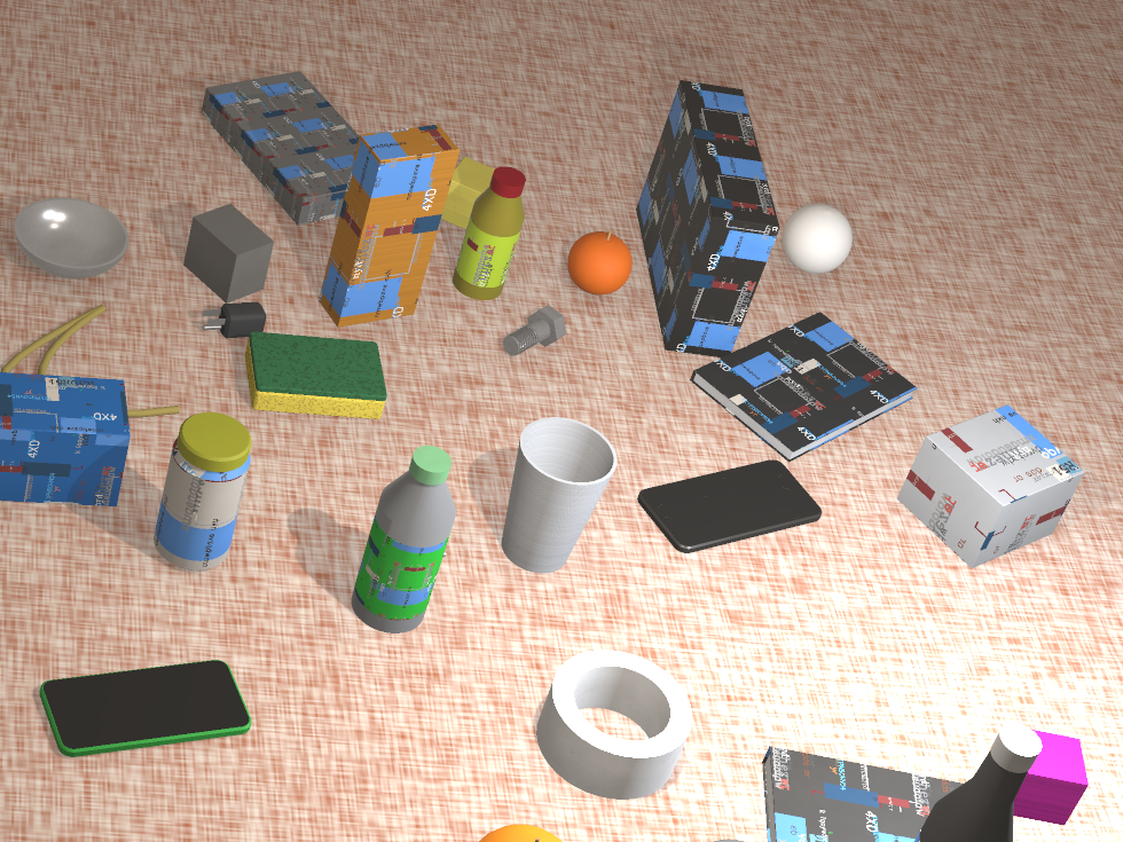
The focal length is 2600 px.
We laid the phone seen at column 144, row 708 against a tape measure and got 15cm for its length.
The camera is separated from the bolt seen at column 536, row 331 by 237cm.
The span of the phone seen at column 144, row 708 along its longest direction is 15cm.
